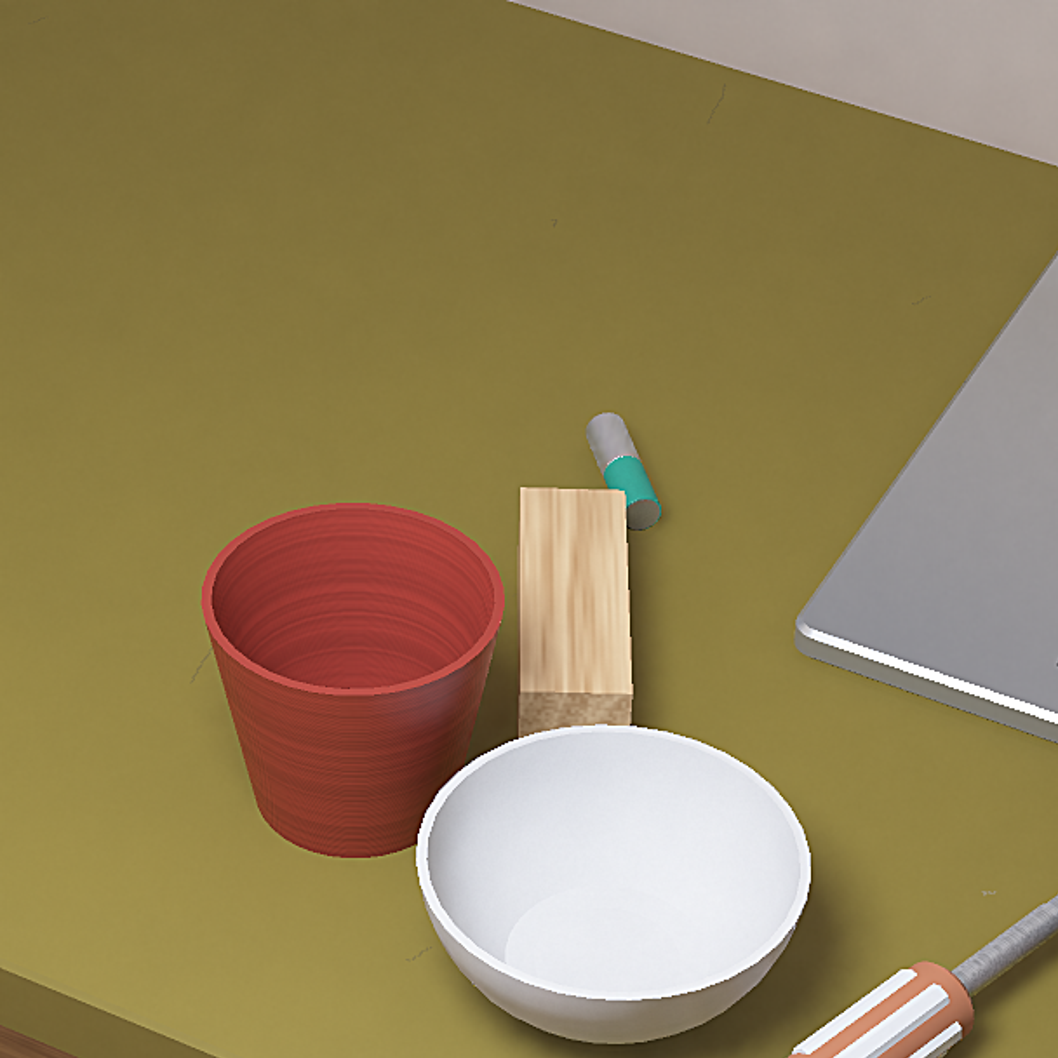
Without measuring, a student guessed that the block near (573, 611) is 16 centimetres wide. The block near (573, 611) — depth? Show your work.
Real size ≈ 3.6 cm
Edge pixels: (517, 613), (629, 613)
Size in pixels = 629 - 517 = 112 px
Focal length ≈ 3220 px
Depth = focal length × real size / size in pixels = 3220 × 3.6 / 112 = 103.5 cm
